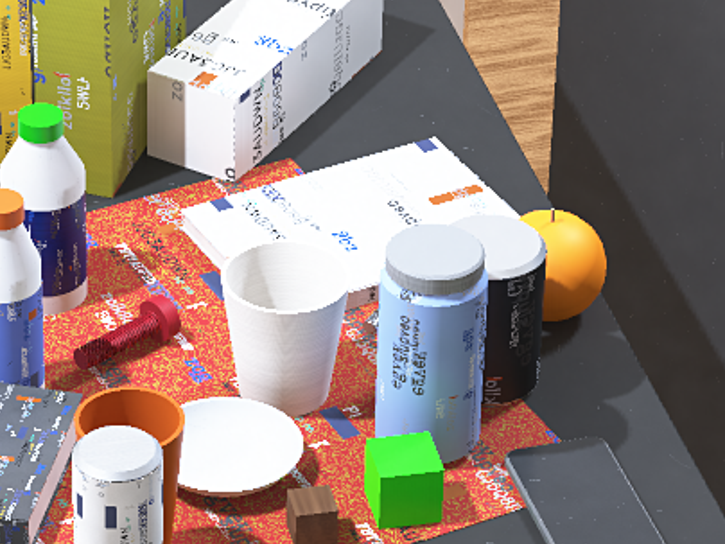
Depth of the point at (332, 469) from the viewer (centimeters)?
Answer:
Around 237 centimeters
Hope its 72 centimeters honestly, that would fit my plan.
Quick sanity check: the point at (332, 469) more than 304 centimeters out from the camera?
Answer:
No
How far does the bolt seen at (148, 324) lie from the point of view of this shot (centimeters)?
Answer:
Around 247 centimeters
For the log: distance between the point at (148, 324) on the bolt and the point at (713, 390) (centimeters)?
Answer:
Around 76 centimeters
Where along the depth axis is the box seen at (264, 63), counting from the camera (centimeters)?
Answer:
Around 265 centimeters
